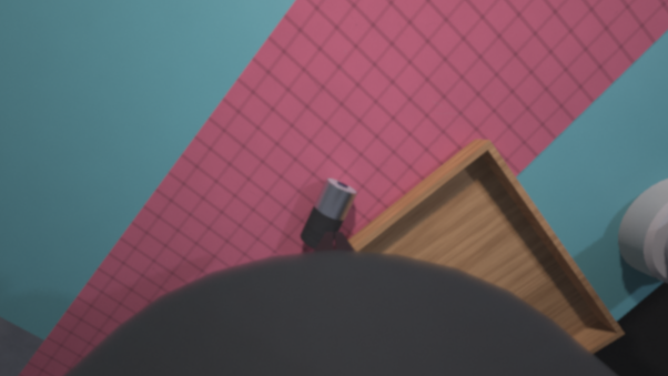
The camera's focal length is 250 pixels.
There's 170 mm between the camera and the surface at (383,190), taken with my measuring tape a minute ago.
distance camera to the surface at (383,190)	170 mm.
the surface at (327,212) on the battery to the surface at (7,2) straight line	217 mm.
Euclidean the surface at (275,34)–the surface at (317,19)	26 mm.
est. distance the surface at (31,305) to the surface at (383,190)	271 mm.
